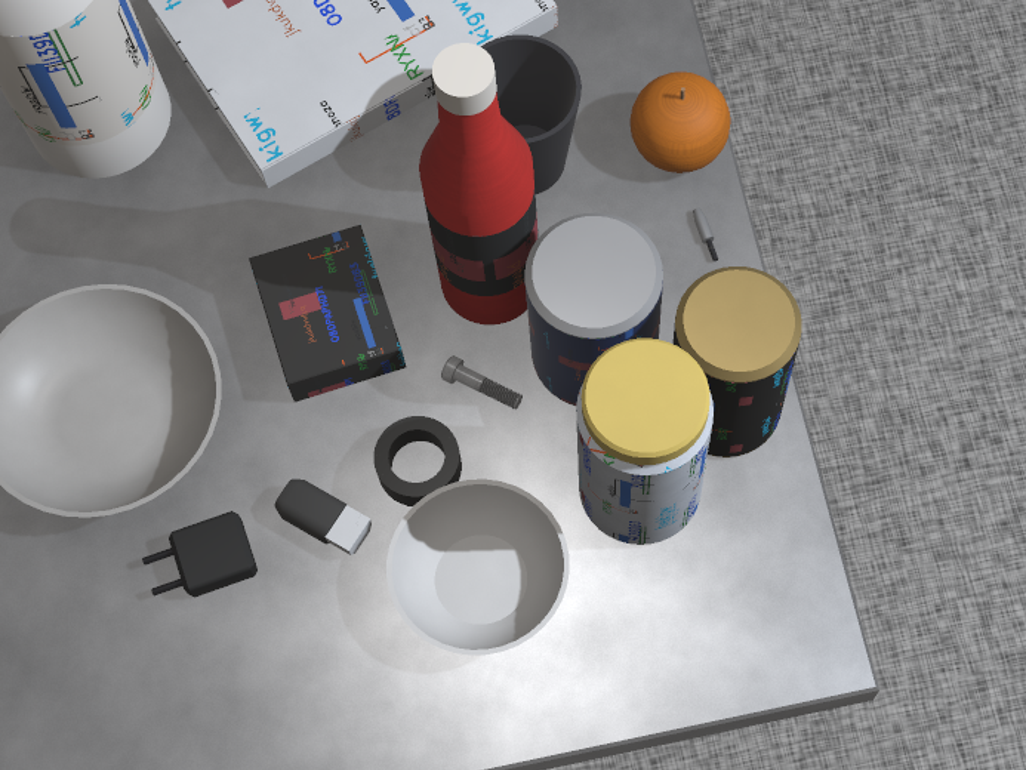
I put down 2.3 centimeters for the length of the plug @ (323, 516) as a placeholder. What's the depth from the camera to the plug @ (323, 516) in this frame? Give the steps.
True size: about 5.3 cm
Edges: (282, 493), (363, 539)
Apparent size = sqrt((363 - 282)^2 + (539 - 493)^2) = 93 px
Focal length: about 1800 px
Distance from the camera = focal length * true size / apparent size = 1800 * 5.3 / 93 = 102.6 cm
